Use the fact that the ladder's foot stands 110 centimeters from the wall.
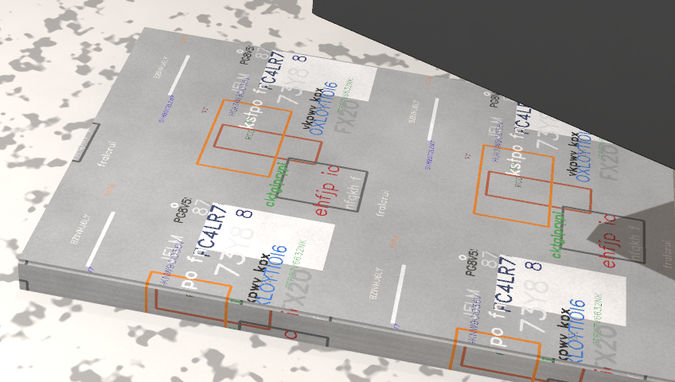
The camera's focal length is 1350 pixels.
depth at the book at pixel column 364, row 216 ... 44.1 centimeters
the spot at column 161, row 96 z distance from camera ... 48.3 centimeters
